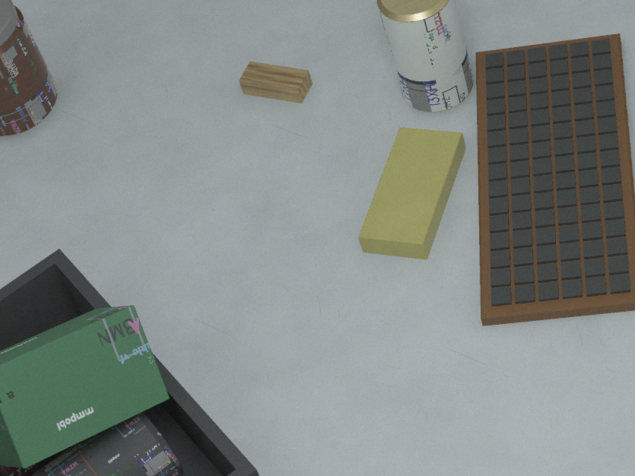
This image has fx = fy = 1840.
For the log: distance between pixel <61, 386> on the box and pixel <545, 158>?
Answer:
Close to 0.47 m.
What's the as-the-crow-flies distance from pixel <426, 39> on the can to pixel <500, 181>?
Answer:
Roughly 0.14 m in a straight line.
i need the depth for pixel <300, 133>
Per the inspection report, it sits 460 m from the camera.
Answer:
I think there's been a mix-up: it looks like 1.67 m, not 460 m.
